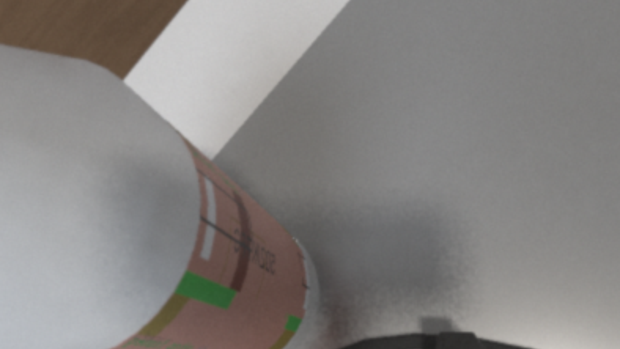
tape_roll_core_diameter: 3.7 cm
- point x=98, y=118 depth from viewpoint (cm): 9
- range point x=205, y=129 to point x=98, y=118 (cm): 15
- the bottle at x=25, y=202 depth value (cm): 8
